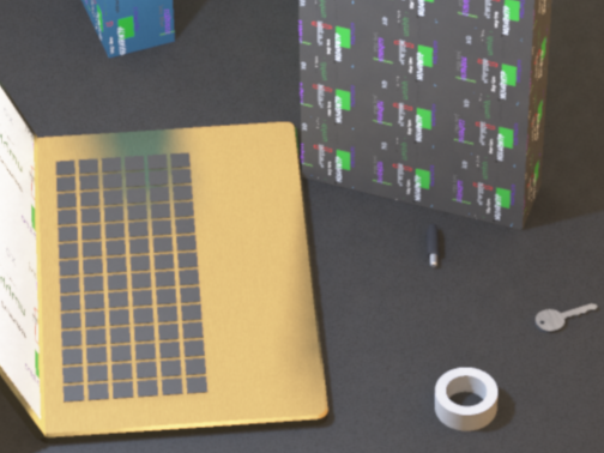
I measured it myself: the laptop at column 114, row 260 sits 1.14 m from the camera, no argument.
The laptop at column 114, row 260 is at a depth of 1.14 m.
